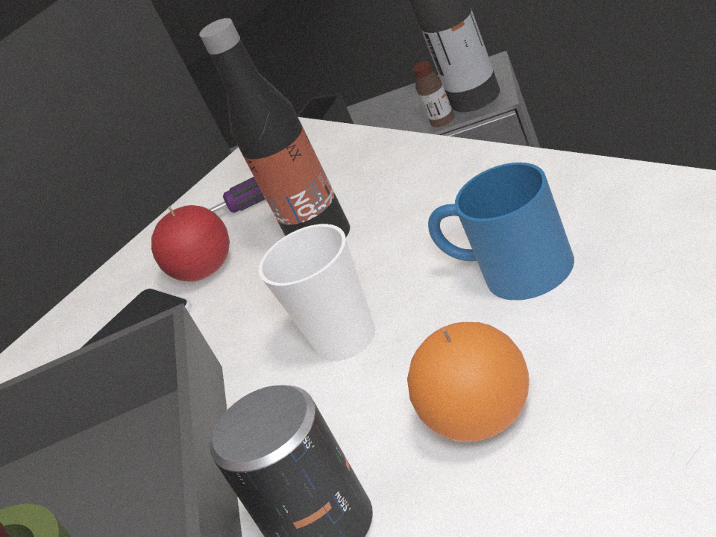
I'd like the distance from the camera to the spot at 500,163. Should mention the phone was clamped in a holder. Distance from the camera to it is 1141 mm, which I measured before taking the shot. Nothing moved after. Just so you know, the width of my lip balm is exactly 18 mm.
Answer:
1141 mm
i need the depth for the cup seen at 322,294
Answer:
938 mm
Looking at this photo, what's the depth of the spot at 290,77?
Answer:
3590 mm
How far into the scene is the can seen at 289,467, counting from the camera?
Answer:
753 mm
